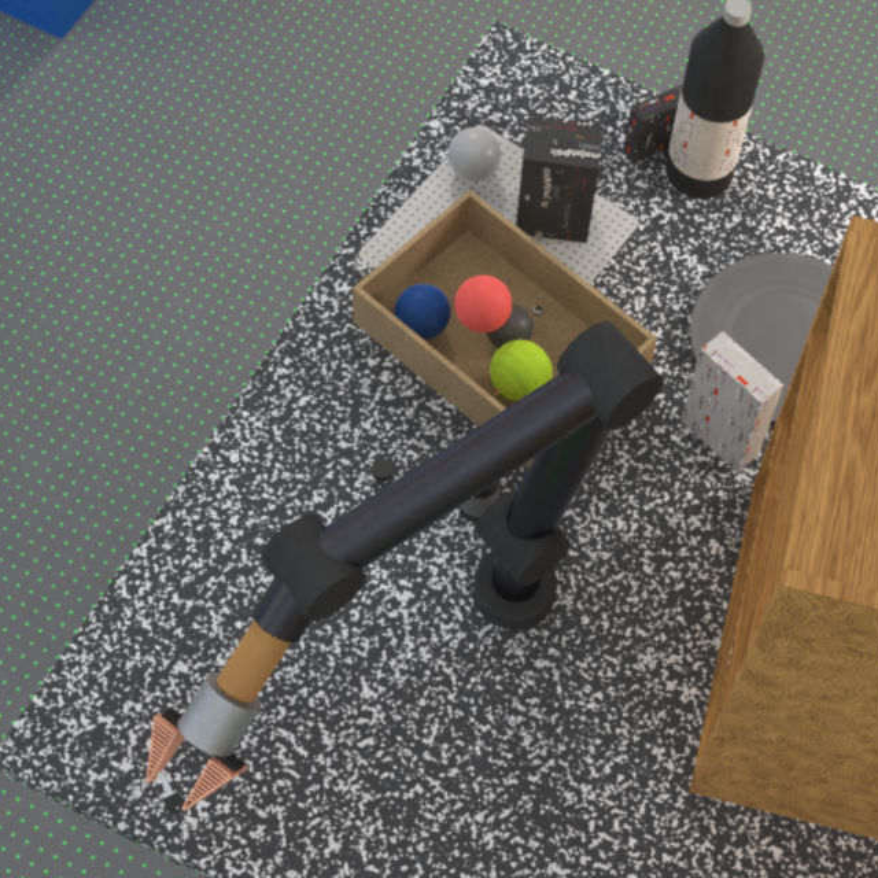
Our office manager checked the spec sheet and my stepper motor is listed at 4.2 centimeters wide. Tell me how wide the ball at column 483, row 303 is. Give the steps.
Depth ≈ 219.5 cm
Edges: (454, 304), (511, 304)
Apparent size = 511 - 454 = 57 px
Focal length ≈ 1910 px
Physical size = depth · apparent size / focal length = 219.5 · 57 / 1910 = 6.6 cm
